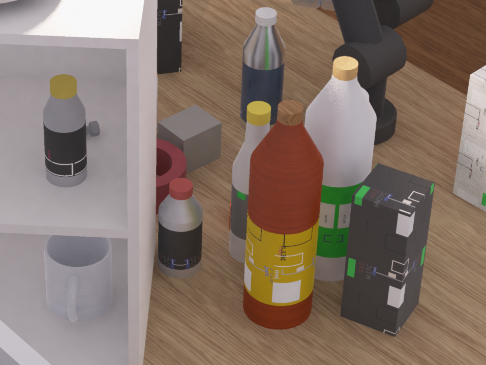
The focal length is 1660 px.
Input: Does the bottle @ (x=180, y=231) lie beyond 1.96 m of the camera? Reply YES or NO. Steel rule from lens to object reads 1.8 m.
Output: NO
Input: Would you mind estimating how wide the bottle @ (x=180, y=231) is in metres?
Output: 0.05 m
